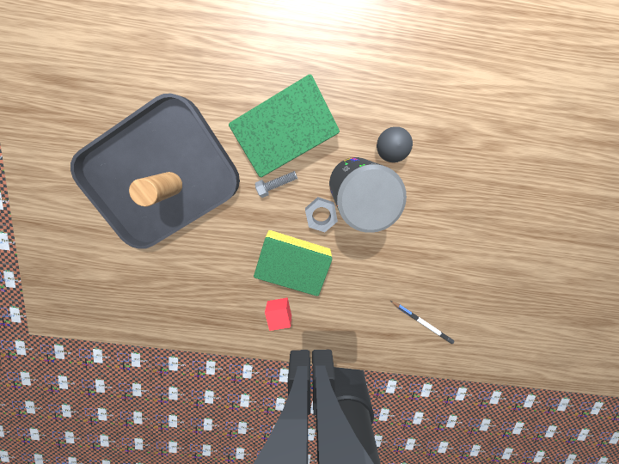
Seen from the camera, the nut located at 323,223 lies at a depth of 0.409 m.
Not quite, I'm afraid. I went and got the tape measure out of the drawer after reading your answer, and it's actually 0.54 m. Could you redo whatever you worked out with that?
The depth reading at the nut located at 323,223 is 0.54 m.
